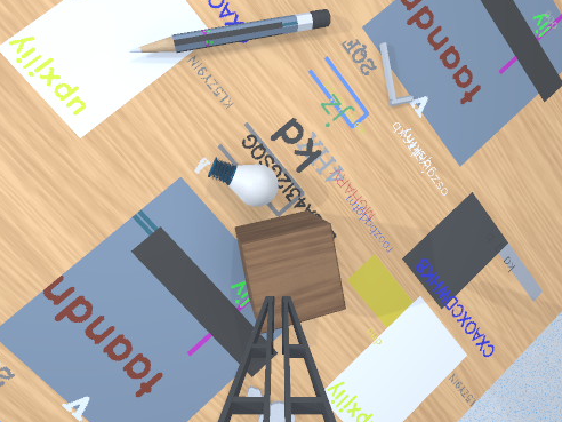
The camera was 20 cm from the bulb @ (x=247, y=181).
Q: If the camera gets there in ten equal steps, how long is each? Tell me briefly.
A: Going by the figure you gave, it's 2 cm.
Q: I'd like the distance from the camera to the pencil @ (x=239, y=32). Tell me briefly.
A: Depth: 20 cm.
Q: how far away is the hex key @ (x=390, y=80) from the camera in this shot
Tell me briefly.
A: 23 cm from the camera.
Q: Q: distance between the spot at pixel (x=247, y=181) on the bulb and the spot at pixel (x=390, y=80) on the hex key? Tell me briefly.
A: I get 12 cm.
